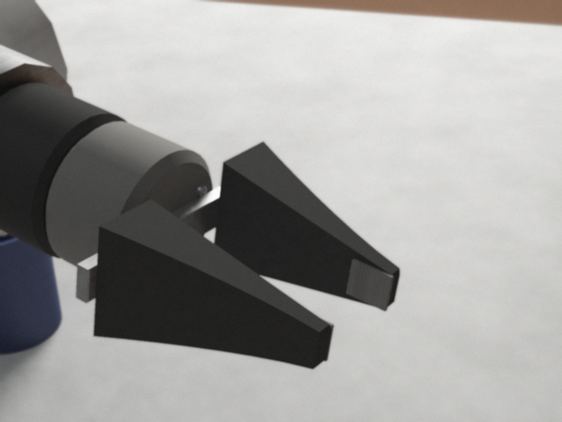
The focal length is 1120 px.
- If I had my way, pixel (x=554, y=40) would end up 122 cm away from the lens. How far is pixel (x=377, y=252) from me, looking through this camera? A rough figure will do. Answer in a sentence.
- The camera is 41 cm from pixel (x=377, y=252).
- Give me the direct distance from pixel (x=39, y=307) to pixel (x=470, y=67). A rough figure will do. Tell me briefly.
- Roughly 54 cm.
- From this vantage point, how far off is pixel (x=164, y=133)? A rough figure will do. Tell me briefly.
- Close to 99 cm.
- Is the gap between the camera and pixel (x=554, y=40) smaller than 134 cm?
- Yep
